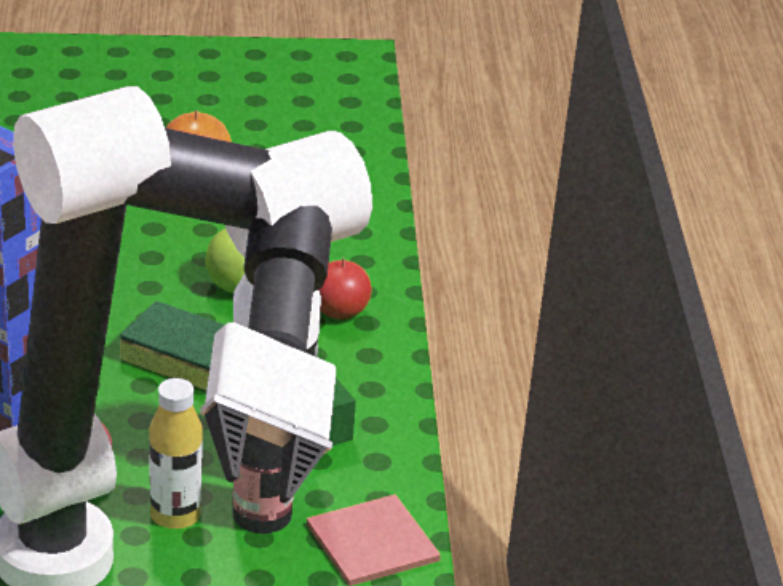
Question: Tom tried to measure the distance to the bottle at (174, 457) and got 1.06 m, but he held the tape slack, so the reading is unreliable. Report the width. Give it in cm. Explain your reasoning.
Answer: Distance ≈ 187.8 cm
Edge pixels: (151, 453), (200, 453)
Apparent size = 200 - 151 = 49 px
Focal length ≈ 2150 px
True size = distance × apparent size / focal length = 187.8 × 49 / 2150 = 4.3 cm
